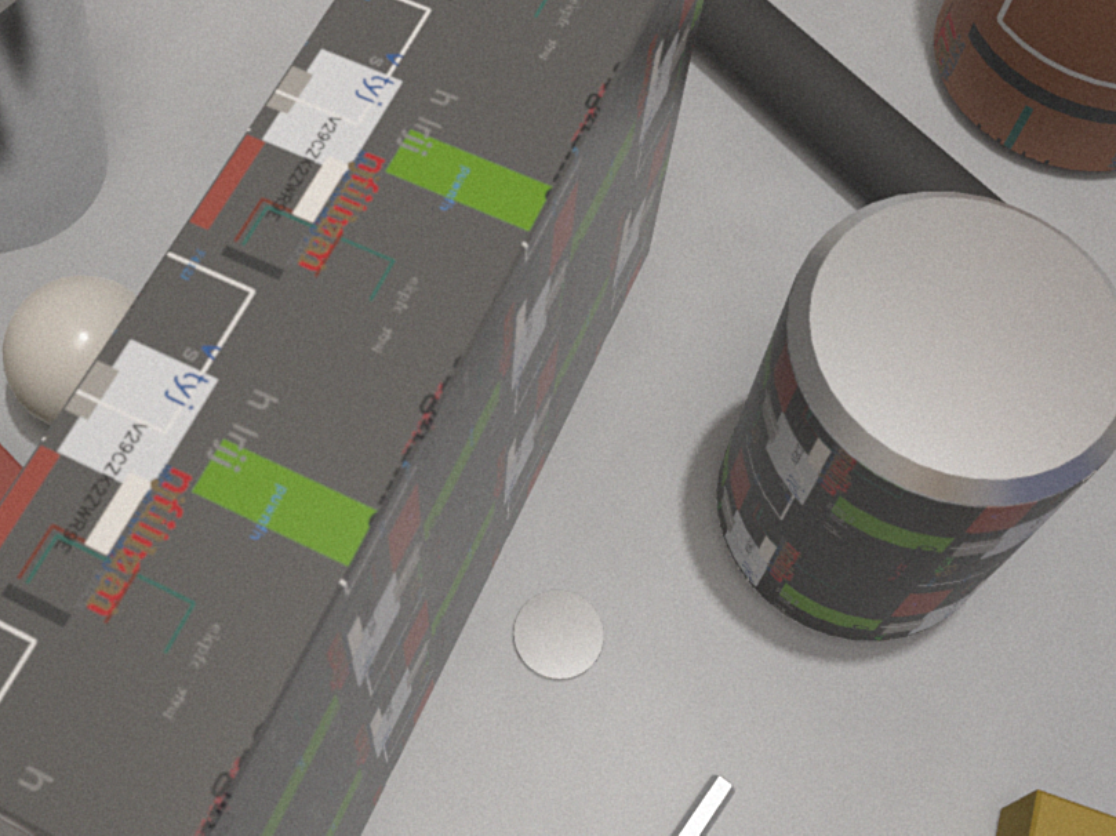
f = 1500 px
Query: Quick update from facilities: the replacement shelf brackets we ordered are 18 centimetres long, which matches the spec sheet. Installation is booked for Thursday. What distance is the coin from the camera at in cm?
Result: About 39.4 centimetres.
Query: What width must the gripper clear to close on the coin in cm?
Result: About 2.3 centimetres.
